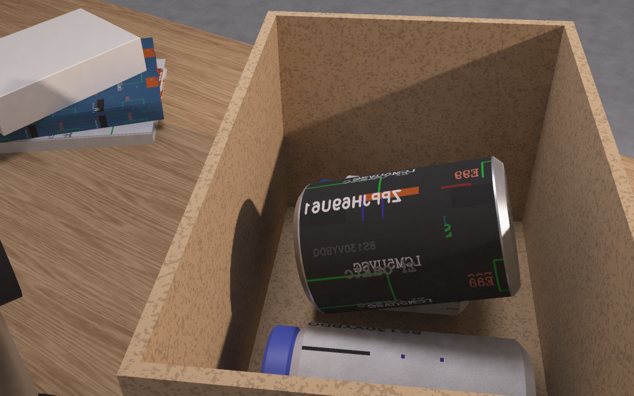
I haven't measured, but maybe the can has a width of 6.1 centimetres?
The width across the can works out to 7.1 centimetres.
